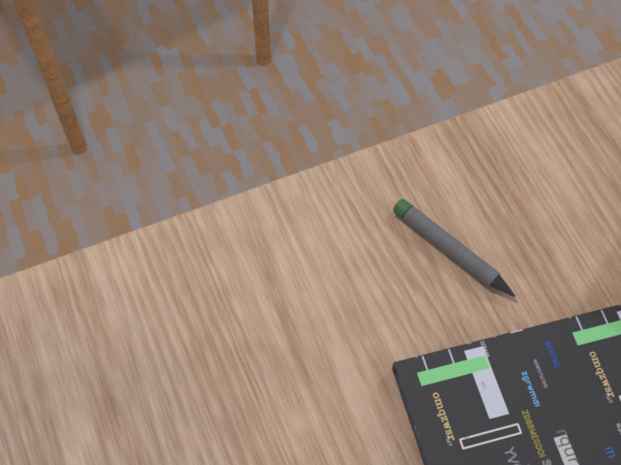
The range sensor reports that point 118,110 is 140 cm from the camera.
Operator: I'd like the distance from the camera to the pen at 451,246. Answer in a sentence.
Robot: Along the camera's viewing axis, the pen at 451,246 is 44 cm out.
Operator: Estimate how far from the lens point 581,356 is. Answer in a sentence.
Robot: Relative to the camera, point 581,356 sits at a depth of 41 cm.
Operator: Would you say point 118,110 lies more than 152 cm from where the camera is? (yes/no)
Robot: No
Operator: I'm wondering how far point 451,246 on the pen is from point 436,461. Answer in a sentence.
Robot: The Euclidean distance from point 451,246 on the pen to point 436,461 measures 10 cm.
